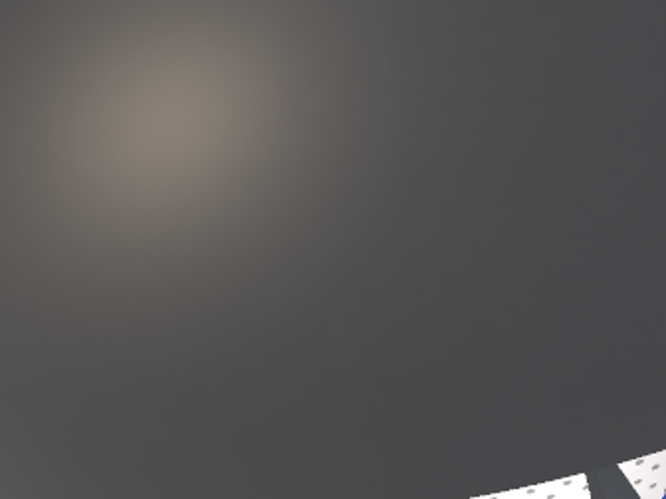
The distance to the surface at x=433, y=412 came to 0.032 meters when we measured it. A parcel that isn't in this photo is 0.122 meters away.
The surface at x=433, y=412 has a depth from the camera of 0.032 meters.
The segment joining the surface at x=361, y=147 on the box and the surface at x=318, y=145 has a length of 0.002 meters.
